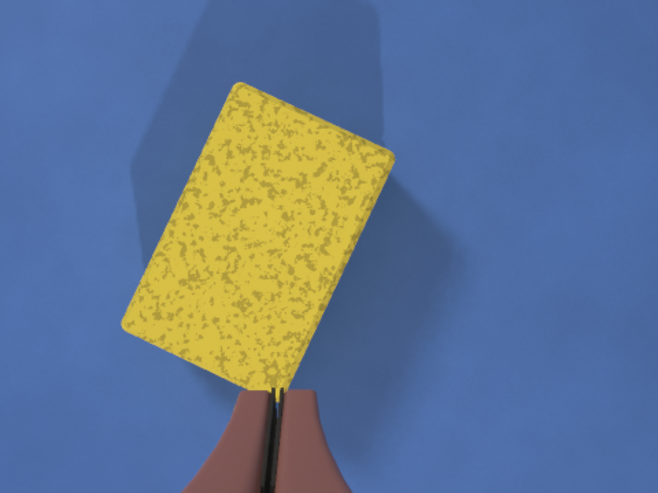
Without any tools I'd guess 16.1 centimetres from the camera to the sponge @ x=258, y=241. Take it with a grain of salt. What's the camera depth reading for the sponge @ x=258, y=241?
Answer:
Around 17.8 centimetres.
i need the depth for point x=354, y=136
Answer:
About 18 centimetres from the camera.
